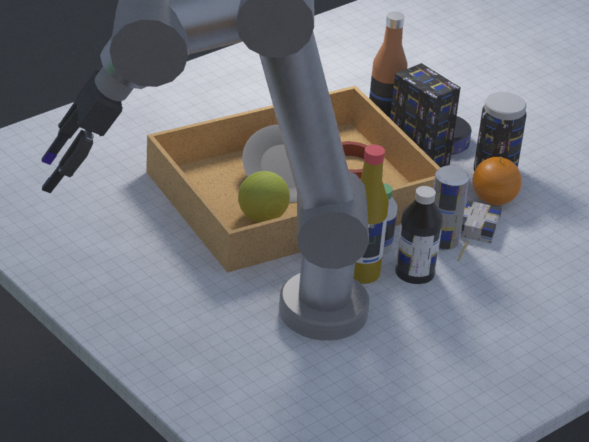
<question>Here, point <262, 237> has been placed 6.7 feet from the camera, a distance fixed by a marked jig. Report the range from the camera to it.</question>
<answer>6.7 feet</answer>
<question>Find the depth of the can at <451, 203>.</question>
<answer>Roughly 6.8 feet</answer>
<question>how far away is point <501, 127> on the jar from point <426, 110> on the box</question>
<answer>Roughly 0.3 feet</answer>
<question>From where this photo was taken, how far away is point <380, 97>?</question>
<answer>Roughly 7.4 feet</answer>
